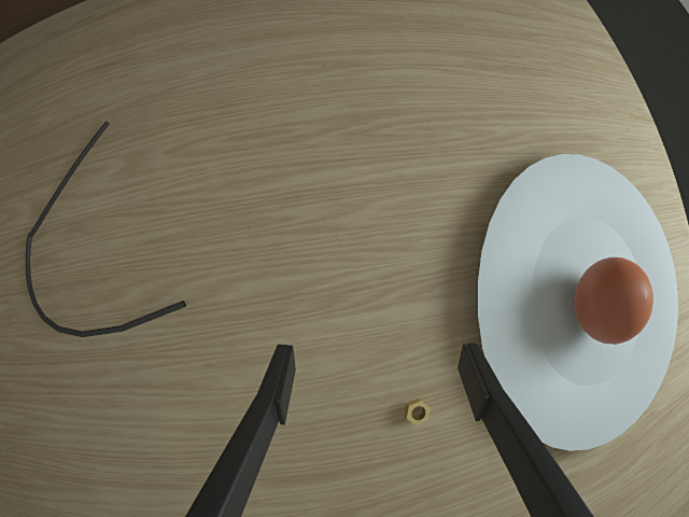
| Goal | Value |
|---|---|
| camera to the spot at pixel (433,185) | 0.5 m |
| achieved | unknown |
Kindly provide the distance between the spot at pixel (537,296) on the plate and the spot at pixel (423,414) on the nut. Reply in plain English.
Approximately 0.129 m.
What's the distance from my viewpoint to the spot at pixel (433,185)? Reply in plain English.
Approximately 0.264 m.
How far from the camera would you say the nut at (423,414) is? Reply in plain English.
It's 0.23 m away.
